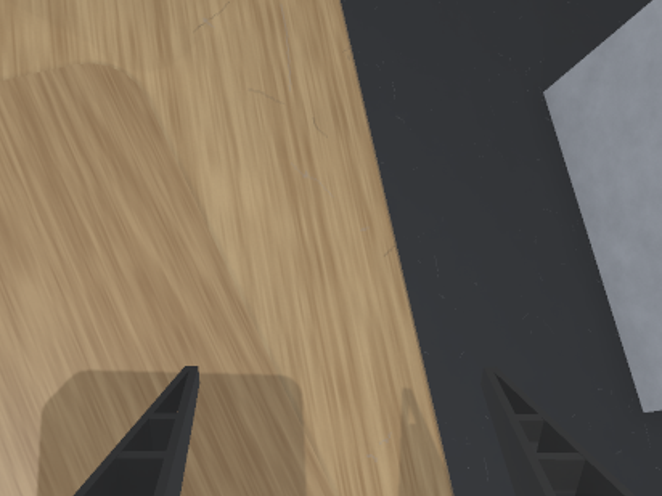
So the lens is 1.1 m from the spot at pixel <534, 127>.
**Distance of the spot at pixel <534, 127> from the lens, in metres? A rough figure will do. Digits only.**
1.1

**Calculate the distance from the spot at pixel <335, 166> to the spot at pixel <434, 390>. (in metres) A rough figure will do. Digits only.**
0.74

